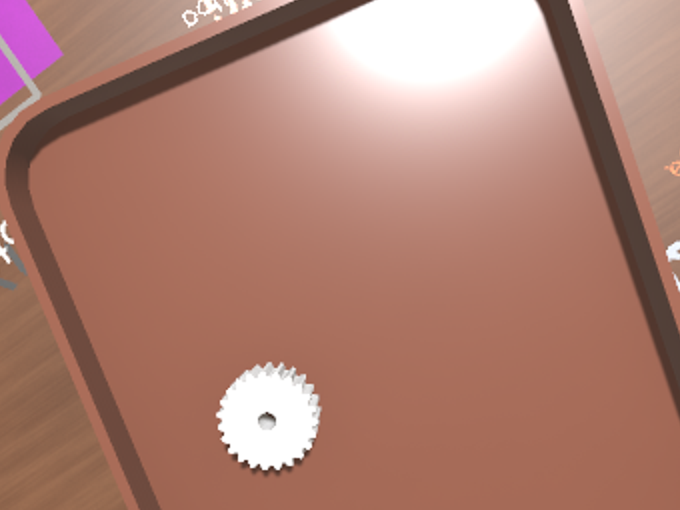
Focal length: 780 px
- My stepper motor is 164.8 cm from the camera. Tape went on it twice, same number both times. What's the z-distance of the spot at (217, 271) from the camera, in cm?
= 23.7
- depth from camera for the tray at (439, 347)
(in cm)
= 23.5
